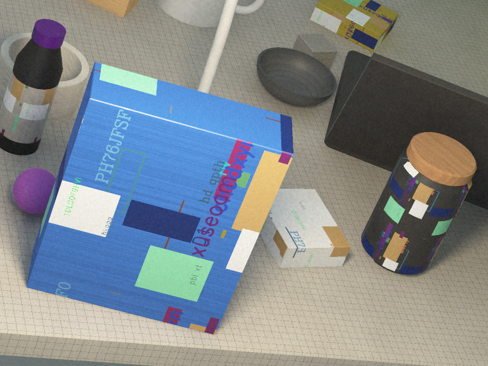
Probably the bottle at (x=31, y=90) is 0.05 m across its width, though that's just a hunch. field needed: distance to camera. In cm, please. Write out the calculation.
True size ≈ 4.4 cm
Opposite edges: (9, 80), (55, 93)
Apparent size = √((55 − 9)² + (93 − 80)²) = 48 px
Focal length ≈ 1540 px
Depth = focal length × true size ÷ apparent size = 1540 × 4.4 ÷ 48 = 141.2 cm
